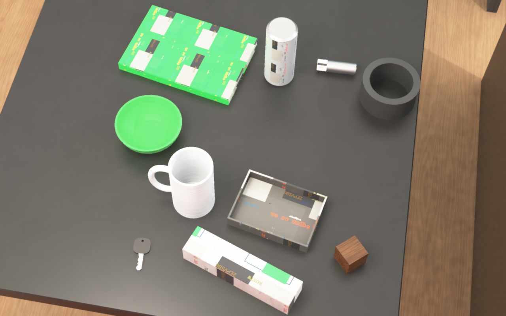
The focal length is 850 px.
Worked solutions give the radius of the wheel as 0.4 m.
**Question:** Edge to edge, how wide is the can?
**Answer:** 0.05 m

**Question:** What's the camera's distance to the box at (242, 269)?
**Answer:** 1.3 m

